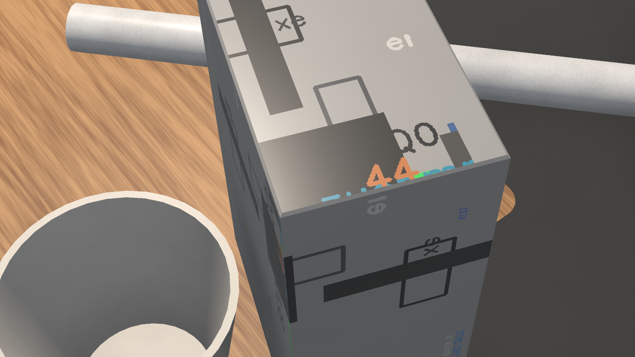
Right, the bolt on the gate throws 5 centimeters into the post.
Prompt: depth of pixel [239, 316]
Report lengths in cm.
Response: Roughly 41.5 centimeters.

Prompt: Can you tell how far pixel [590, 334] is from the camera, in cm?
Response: Roughly 40.6 centimeters.

